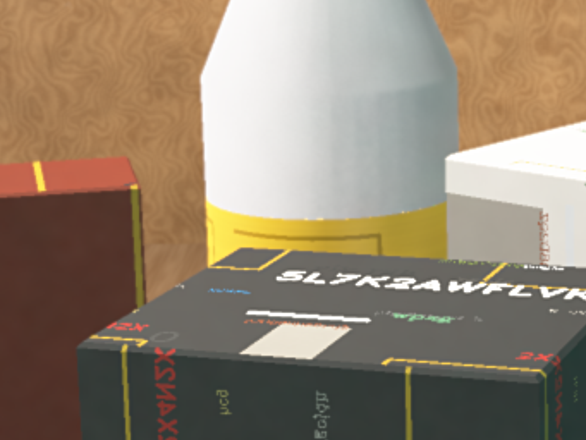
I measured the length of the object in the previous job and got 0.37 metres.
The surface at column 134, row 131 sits 1.293 metres from the camera.
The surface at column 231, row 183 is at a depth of 0.69 metres.
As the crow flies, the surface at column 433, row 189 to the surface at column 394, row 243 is 0.02 metres.
